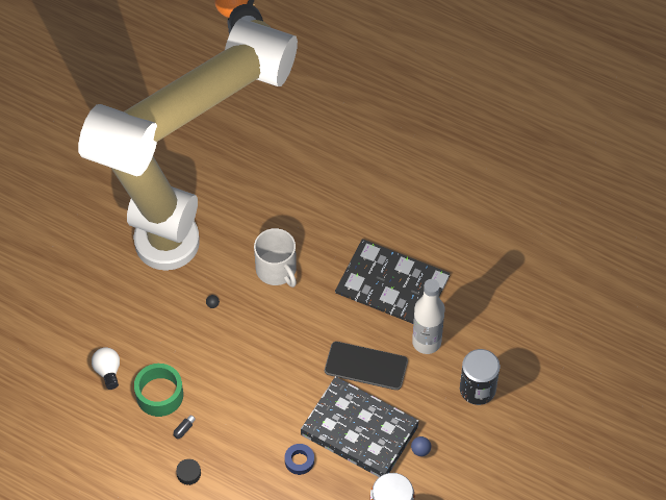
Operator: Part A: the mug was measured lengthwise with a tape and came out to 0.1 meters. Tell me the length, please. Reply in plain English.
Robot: The longest visible dimension of the mug is 0.1 meters.
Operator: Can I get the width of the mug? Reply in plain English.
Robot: Measured across, the mug comes to 0.07 meters.
